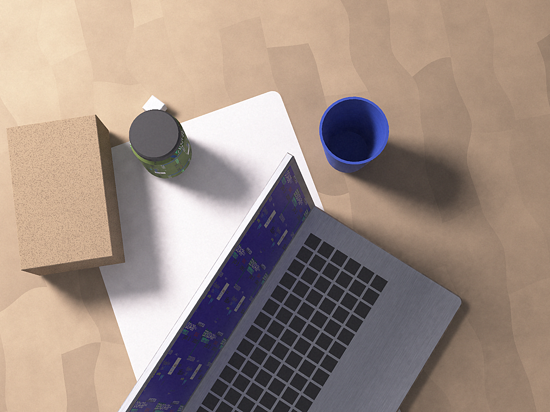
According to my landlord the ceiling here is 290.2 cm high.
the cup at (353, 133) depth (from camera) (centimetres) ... 107.4
